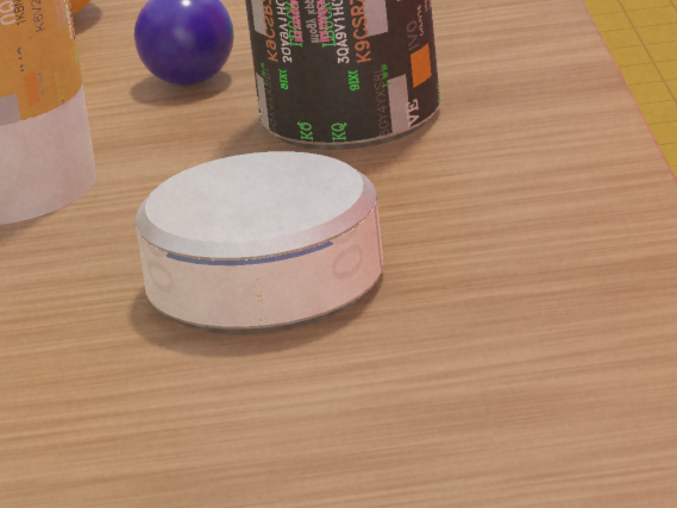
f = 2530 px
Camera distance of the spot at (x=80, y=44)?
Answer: 45 inches
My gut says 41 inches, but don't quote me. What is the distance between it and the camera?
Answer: 45 inches
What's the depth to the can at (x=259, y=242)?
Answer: 33 inches
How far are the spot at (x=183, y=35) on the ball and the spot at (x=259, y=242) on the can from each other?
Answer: 9 inches
